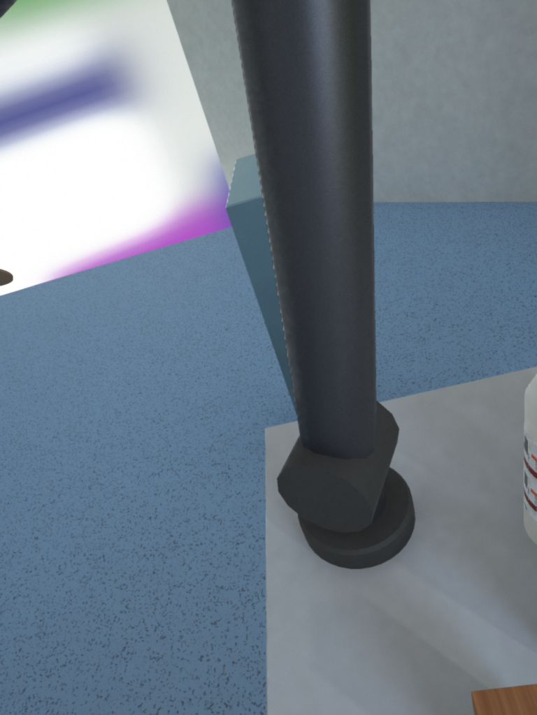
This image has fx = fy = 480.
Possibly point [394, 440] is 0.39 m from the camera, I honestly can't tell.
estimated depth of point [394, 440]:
0.539 m
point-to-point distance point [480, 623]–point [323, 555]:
0.171 m
